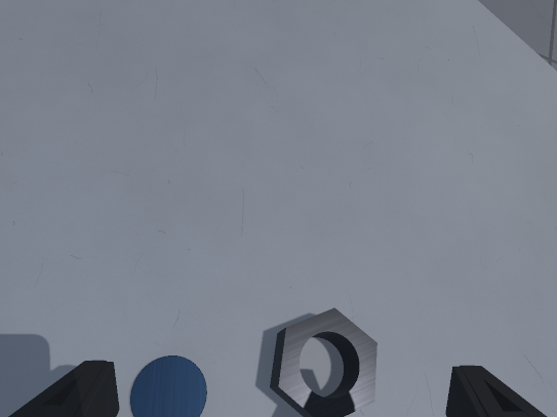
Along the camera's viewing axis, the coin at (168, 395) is 15.1cm out.
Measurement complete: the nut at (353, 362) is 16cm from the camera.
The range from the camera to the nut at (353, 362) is 16cm.
